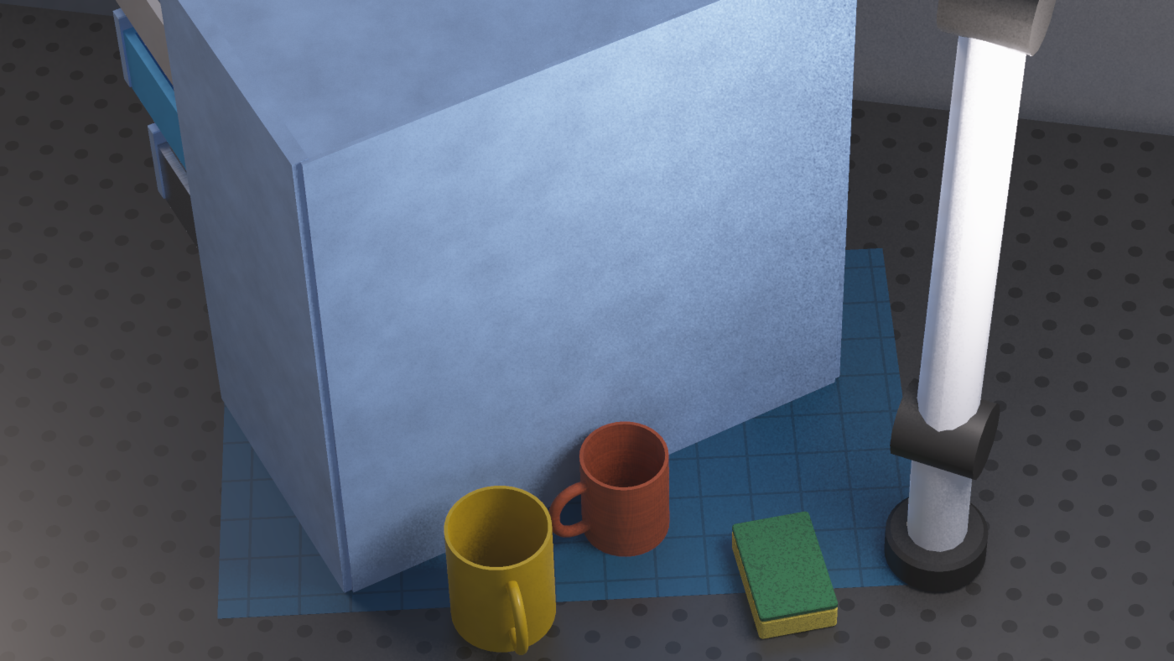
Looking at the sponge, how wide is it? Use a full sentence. The sponge has a width of 0.07 meters.
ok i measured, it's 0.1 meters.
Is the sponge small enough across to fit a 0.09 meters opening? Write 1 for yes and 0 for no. 0
